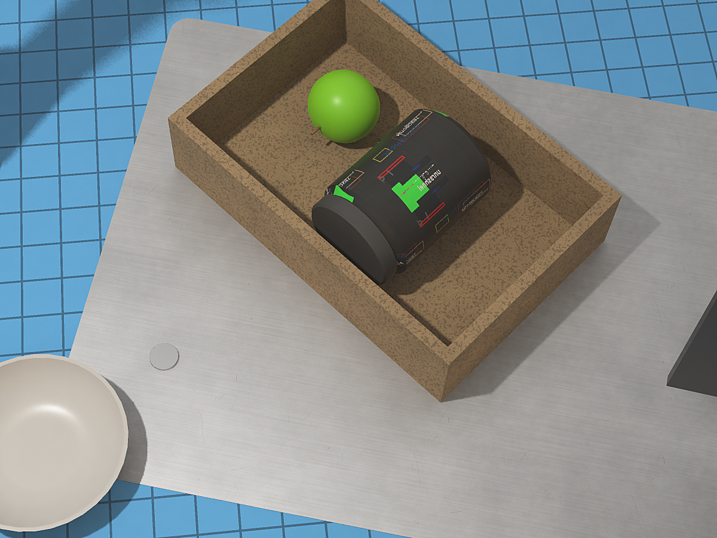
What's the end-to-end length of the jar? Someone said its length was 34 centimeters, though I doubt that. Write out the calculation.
Distance ≈ 114.3 cm
Edge pixels: (340, 252), (468, 133)
Apparent span = sqrt((468 - 340)^2 + (252 - 133)^2) = 175 px
Focal length ≈ 1460 px
Real span = distance * apparent span / focal length = 114.3 * 175 / 1460 = 13.7 cm
